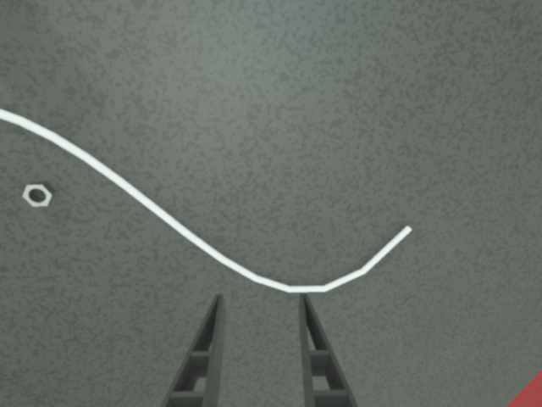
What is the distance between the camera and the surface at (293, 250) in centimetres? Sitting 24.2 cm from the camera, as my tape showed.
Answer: 24.2 centimetres
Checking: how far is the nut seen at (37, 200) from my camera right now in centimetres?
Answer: 18.9 centimetres
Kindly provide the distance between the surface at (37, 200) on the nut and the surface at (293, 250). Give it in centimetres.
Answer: 16.4 centimetres
